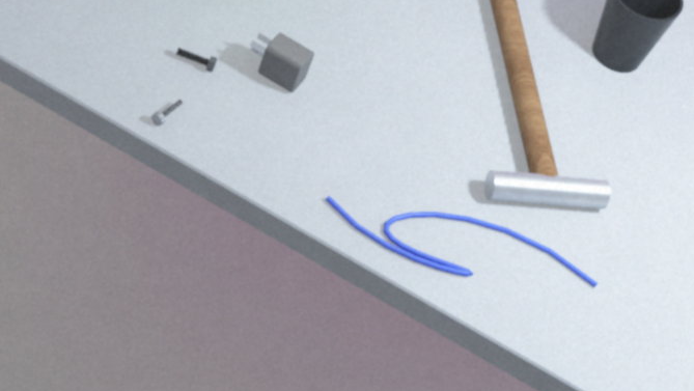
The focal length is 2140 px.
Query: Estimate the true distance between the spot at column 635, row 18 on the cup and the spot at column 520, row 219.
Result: 0.24 m
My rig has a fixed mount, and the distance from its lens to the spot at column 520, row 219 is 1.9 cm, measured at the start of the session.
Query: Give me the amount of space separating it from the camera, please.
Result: Roughly 1.9 m. The 1.9 cm figure must have the wrong number or unit.
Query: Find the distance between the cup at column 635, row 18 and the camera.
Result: 1.99 m
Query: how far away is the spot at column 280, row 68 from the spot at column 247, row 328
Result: 1.01 m
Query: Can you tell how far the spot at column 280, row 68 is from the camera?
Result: 1.9 m
